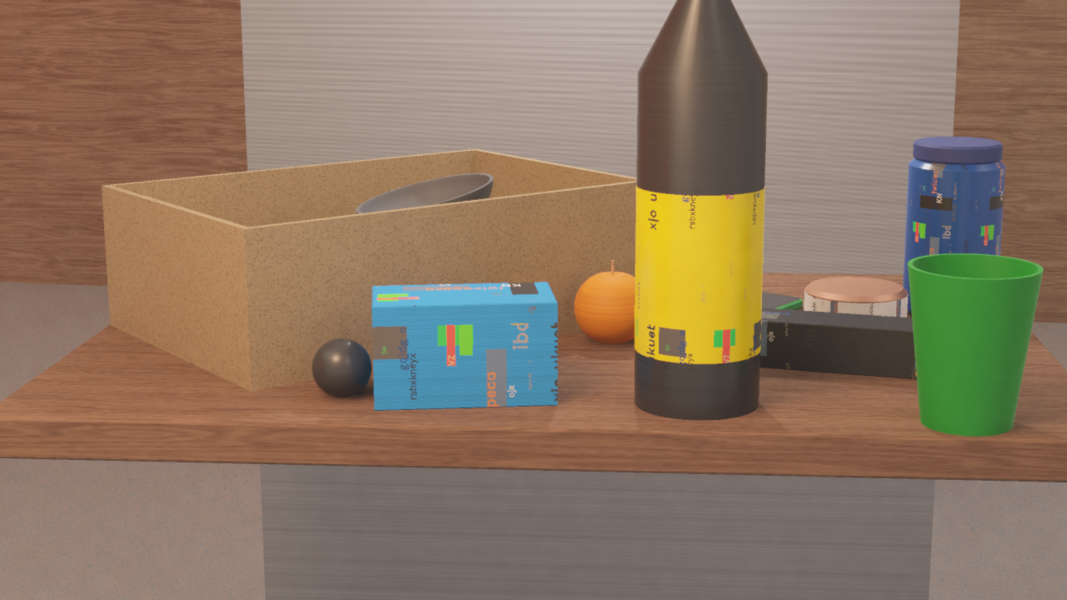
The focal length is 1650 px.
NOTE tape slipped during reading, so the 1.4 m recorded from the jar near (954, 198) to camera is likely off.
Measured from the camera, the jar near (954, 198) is 1.377 m away.
